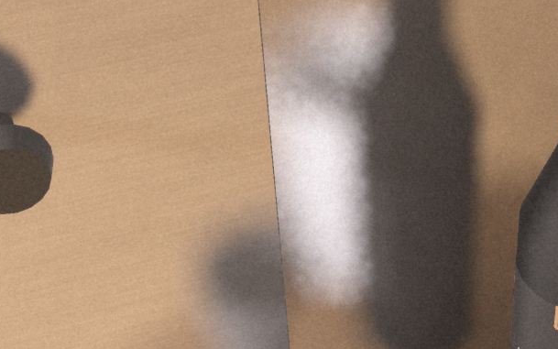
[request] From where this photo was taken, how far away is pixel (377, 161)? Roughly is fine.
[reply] 50 cm.
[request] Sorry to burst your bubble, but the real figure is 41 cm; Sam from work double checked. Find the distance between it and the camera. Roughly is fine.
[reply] 41 cm.
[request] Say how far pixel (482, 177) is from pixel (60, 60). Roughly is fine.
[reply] 18 cm.
